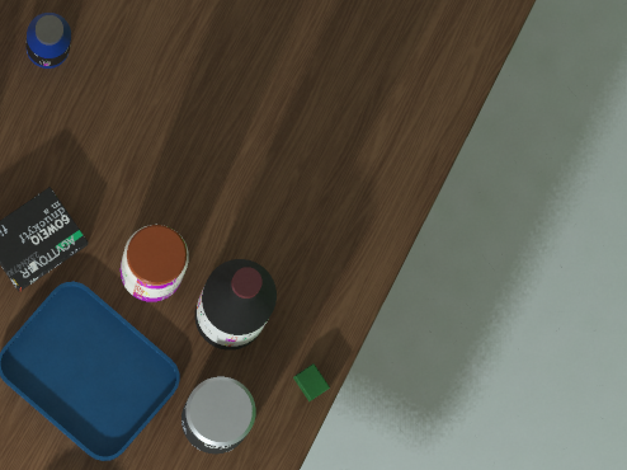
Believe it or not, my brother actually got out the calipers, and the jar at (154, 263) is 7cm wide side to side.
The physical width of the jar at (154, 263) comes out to 7cm.
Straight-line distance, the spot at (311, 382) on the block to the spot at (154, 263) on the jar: 25cm.
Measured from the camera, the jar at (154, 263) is 453cm away.
